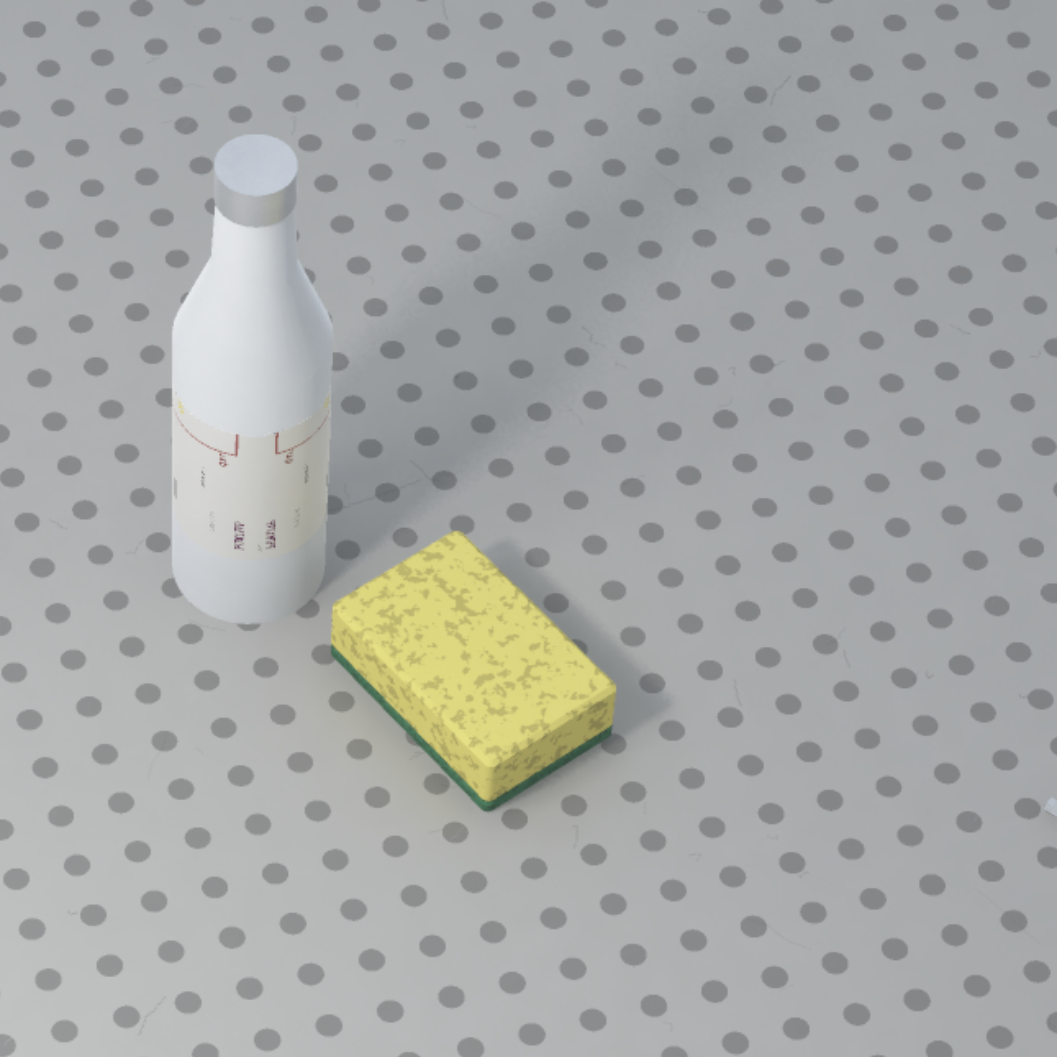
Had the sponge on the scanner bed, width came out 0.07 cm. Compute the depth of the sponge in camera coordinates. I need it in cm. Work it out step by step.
0.07 cm can't be right, so I'll go by the picture.
True size ≈ 6.9 cm
Edge pixels: (408, 732), (536, 607)
Size in pixels = √((536 − 408)² + (732 − 607)²) = 179 px
Focal length ≈ 5420 px
Distance from the camera = focal length × true size / size in pixels = 5420 × 6.9 / 179 = 208.9 cm
